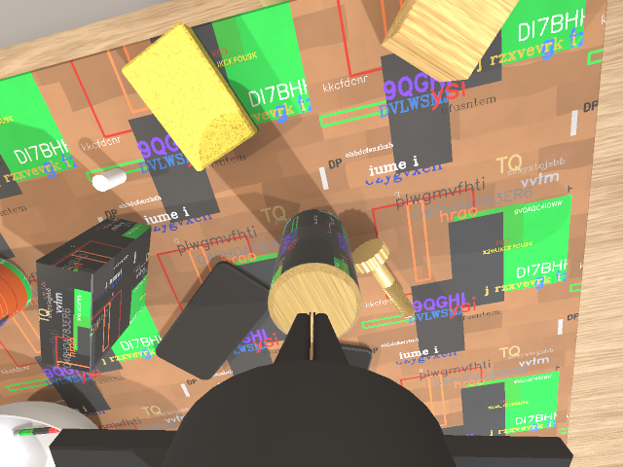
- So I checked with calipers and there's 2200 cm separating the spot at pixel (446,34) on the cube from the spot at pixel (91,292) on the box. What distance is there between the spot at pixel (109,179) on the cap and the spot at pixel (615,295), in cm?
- 156.8 cm
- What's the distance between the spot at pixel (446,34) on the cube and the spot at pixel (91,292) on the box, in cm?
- About 31.3 cm, going by the photo. Is 2200 cm a typo?
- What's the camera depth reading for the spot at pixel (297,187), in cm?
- 32.4 cm
